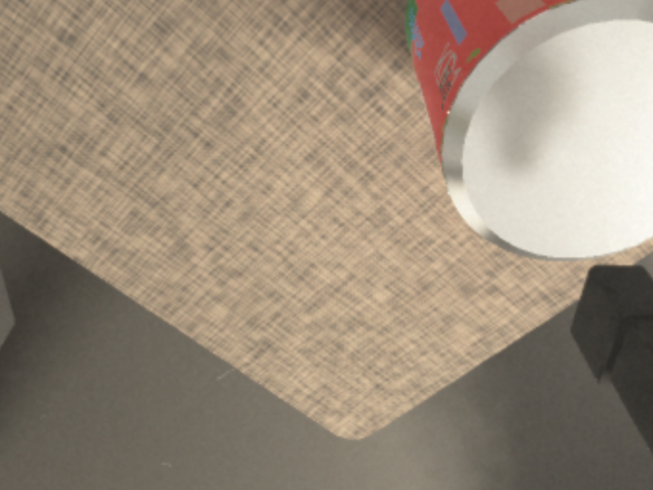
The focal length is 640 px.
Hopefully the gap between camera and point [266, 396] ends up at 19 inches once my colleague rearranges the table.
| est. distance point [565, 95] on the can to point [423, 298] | 7.7 inches. |
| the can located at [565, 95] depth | 5.4 inches. |
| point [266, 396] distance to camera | 14.4 inches. |
